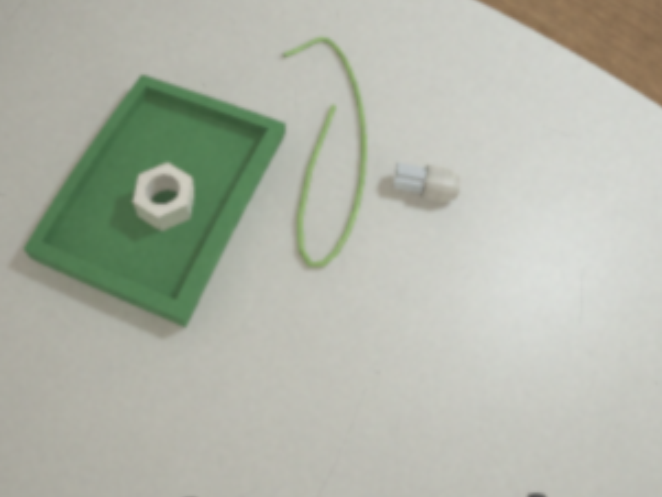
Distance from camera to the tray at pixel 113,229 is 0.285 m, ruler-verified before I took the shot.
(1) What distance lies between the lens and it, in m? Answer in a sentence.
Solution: It's 0.285 m away.
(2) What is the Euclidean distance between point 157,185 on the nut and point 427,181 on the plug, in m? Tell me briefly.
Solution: 0.14 m
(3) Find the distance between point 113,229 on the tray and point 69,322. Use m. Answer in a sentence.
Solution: It comes to 0.051 m.
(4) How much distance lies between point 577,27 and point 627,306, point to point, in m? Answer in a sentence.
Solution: I get 2.026 m.
